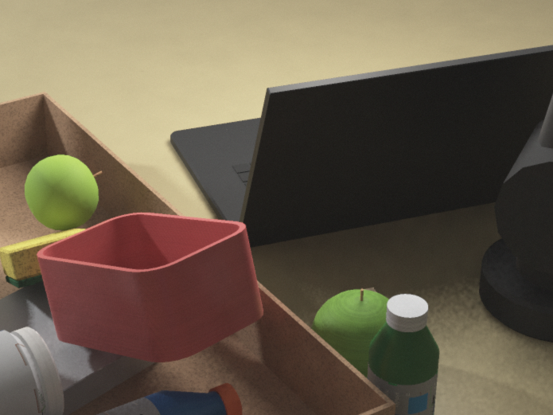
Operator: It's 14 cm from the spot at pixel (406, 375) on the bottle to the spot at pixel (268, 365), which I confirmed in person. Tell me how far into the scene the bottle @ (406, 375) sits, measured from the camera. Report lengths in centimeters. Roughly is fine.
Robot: 82 cm from the camera.
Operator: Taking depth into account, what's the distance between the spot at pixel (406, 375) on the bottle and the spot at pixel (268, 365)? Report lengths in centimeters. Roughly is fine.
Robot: It comes to 14 cm.
